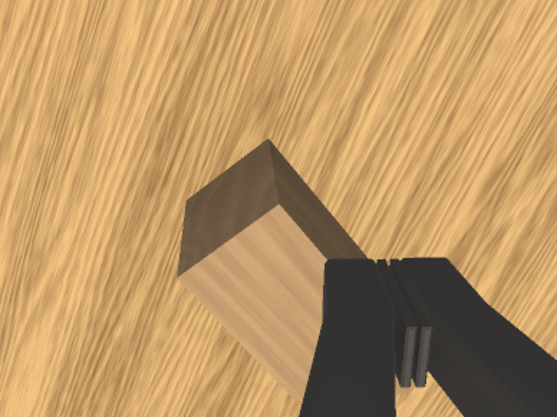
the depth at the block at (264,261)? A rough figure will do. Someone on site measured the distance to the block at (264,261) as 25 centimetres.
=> 25 centimetres
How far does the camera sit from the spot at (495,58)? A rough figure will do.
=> 29 centimetres
